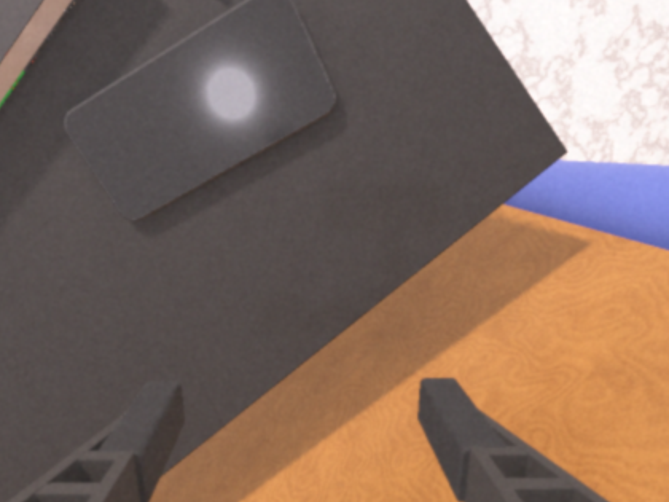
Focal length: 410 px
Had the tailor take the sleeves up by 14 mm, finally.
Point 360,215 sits 282 mm from the camera.
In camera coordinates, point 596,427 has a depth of 227 mm.
